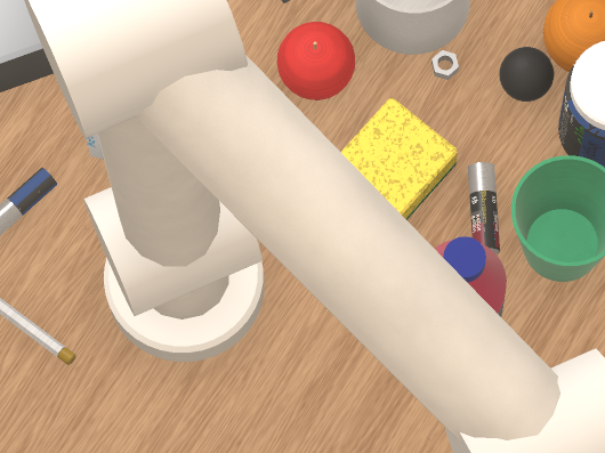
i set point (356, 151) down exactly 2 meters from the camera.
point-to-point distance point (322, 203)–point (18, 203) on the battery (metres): 0.56
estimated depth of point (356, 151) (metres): 2
